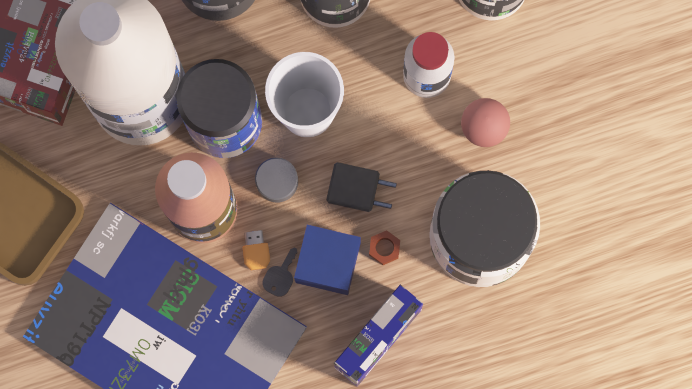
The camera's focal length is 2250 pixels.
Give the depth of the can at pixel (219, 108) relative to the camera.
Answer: 6.1ft
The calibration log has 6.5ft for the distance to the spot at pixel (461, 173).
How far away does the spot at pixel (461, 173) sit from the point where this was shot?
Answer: 6.5ft
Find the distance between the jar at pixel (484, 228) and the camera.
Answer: 6.1ft
